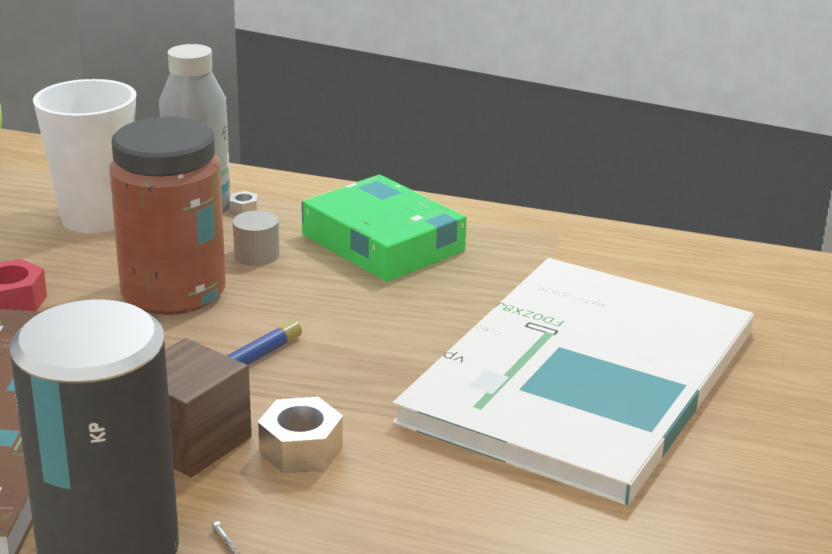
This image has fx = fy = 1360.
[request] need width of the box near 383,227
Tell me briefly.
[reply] Around 10.1 centimetres across.
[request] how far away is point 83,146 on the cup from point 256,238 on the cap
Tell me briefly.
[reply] Estimated: 13.3 centimetres.
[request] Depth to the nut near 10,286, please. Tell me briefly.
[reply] 83.7 centimetres.
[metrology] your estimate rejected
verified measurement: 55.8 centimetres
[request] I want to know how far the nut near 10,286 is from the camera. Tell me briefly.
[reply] From what you told me, 55.8 centimetres.
